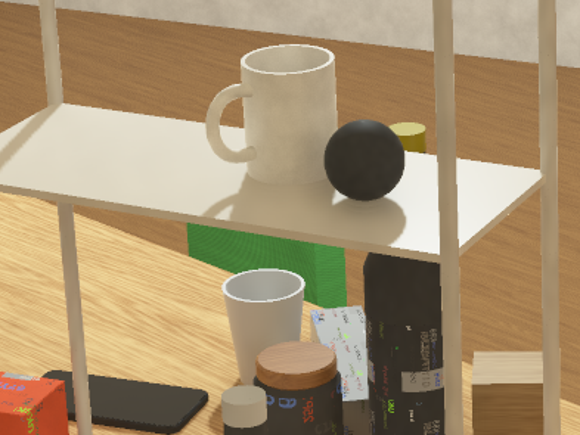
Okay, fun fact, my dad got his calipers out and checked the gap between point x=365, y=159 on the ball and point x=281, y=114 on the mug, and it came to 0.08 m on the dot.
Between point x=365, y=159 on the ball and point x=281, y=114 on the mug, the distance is 0.08 m.
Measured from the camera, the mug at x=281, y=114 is 1.66 m away.
